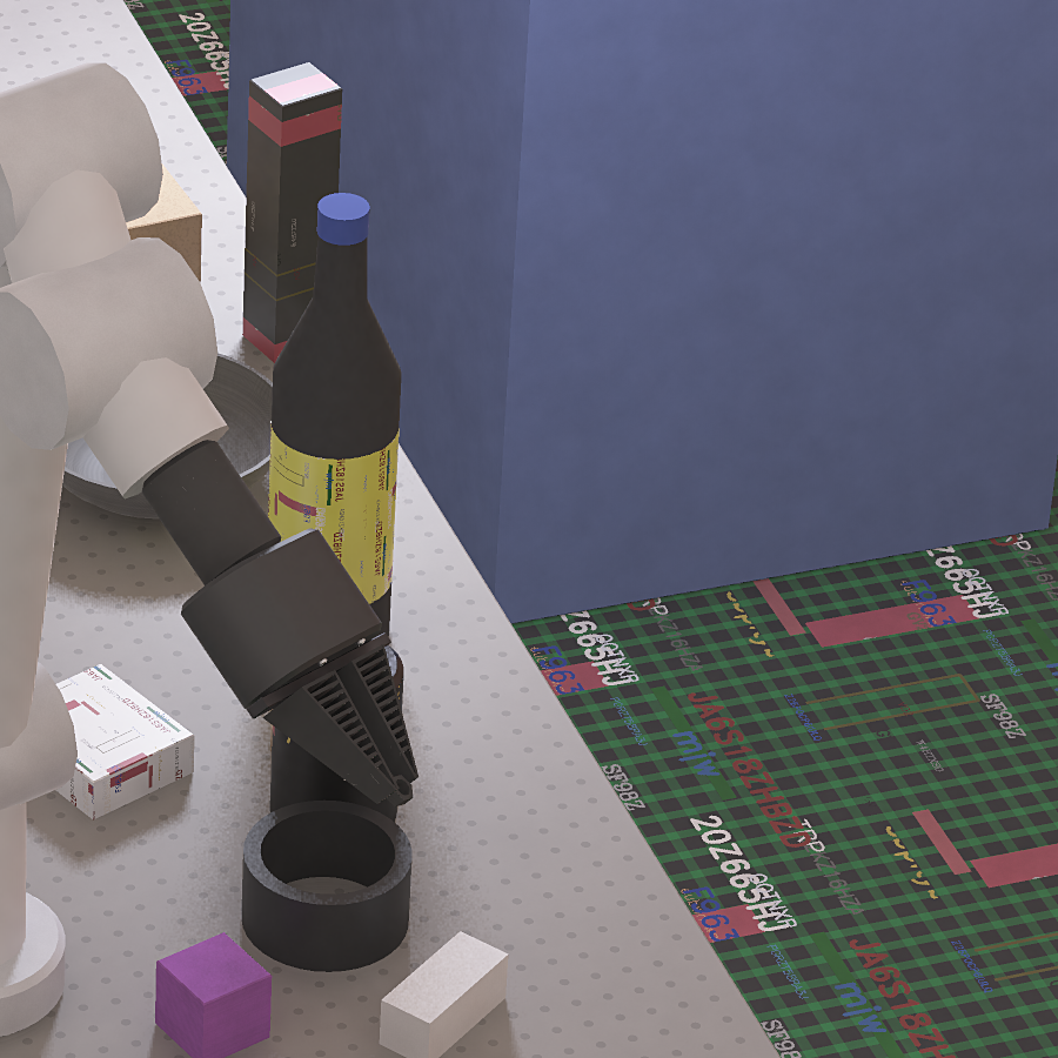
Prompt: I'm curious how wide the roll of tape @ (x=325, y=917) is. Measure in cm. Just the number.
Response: 9

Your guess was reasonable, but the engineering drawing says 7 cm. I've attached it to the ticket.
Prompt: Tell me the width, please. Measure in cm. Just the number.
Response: 7

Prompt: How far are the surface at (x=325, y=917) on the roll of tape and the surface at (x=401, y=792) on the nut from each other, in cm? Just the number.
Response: 34

